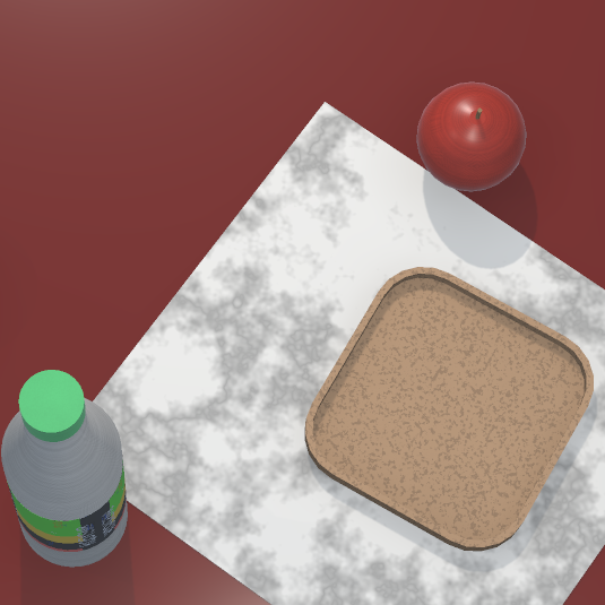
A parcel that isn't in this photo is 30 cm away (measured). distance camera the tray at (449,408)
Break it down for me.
True size: about 13.3 cm
Edge pixels: (344, 348), (553, 467)
Apparent size = sqrt((553 - 344)^2 + (467 - 348)^2) = 241 px
Focal length: about 2310 px
Depth = focal length * true size / apparent size = 2310 * 13.3 / 241 = 127.5 cm
